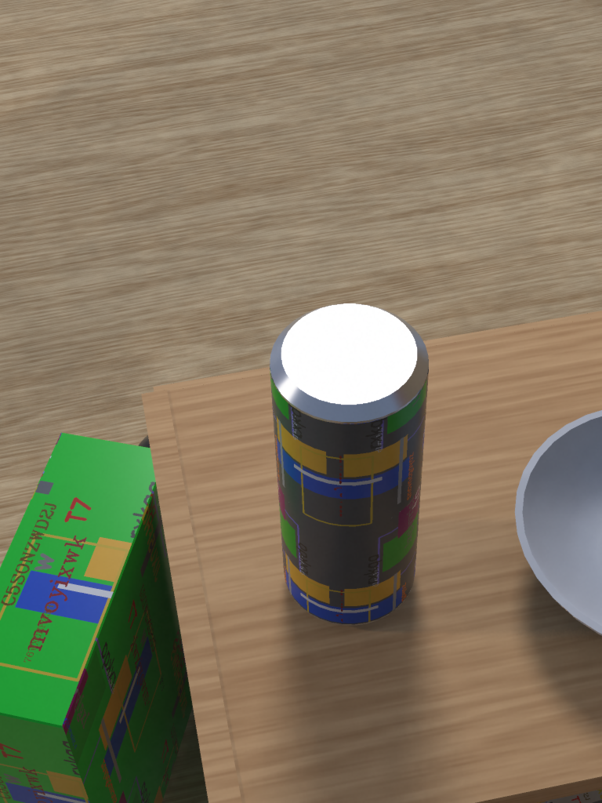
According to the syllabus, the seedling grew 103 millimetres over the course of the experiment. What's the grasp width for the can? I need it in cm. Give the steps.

Distance from the camera ≈ 47.1 cm
Edges: (277, 464), (422, 464)
Size in pixels = 422 − 277 = 145 px
Focal length ≈ 1340 px
Real size = distance from the camera × size in pixels / focal length = 47.1 × 145 / 1340 = 5.1 cm
